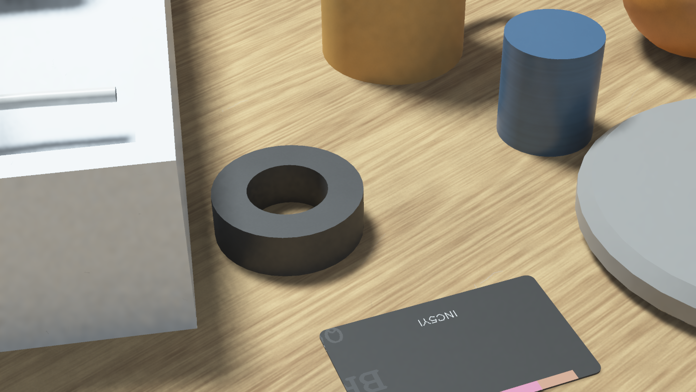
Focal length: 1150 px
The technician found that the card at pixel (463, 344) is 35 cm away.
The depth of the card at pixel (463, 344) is 35 cm.
